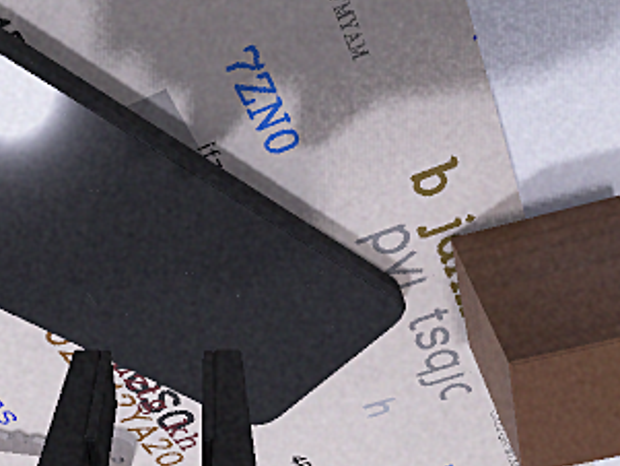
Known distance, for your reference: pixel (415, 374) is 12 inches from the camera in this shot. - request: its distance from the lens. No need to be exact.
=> 12 inches
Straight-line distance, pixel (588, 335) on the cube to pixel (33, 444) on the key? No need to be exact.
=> 9 inches
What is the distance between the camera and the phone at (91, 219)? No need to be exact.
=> 9 inches
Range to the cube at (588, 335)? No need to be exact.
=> 8 inches
